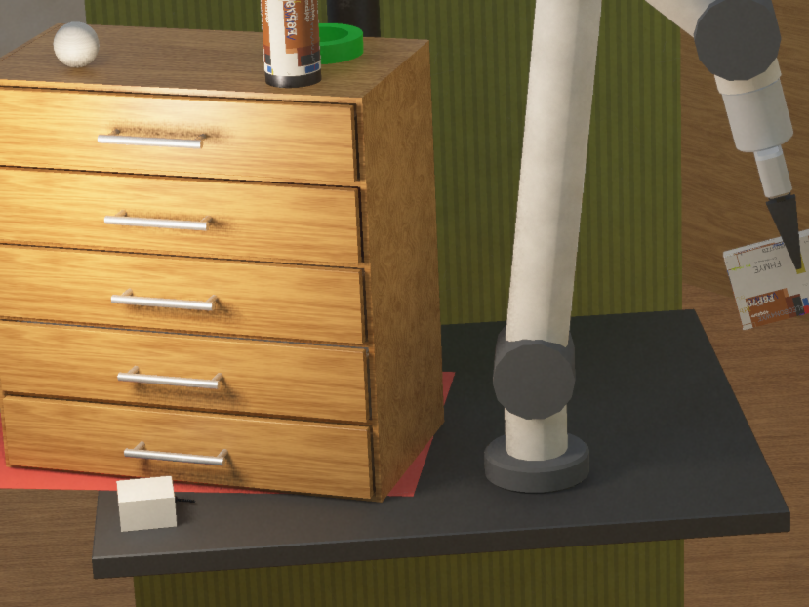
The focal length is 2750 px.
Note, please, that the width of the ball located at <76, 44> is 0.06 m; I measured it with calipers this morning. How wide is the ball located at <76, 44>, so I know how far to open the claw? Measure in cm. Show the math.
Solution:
True size = 6.0 cm (your figure)
No estimate is needed, so the answer is 6.0 cm.
